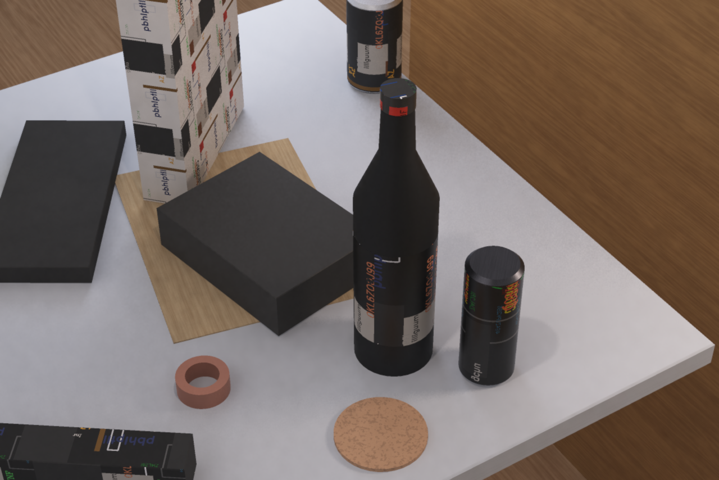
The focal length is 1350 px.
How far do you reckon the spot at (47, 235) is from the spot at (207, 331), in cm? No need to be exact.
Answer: 21
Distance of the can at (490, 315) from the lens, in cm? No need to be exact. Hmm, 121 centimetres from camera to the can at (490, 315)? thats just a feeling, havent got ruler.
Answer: 120
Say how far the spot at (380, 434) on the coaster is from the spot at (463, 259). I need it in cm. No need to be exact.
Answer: 26
